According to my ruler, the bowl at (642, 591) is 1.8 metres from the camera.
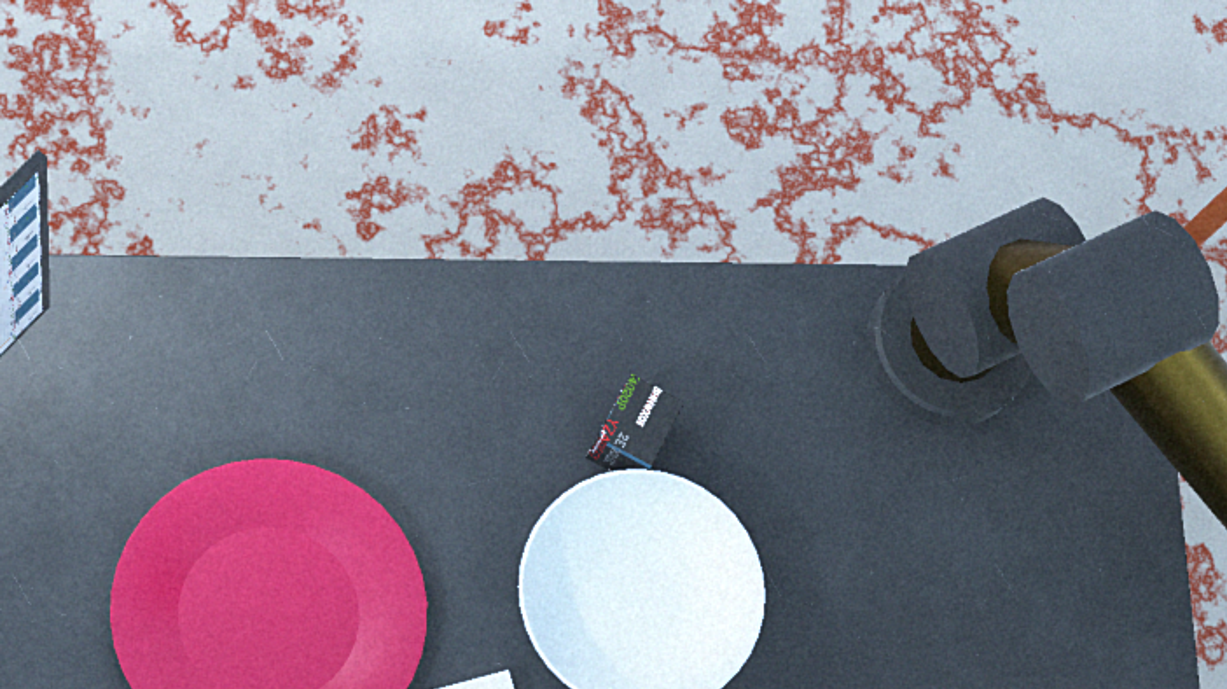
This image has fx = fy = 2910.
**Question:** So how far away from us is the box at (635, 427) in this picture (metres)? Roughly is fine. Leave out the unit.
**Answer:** 1.8

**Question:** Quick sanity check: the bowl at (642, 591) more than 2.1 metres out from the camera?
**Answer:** No.

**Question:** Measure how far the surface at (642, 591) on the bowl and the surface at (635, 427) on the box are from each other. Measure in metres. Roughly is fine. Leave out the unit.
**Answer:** 0.1

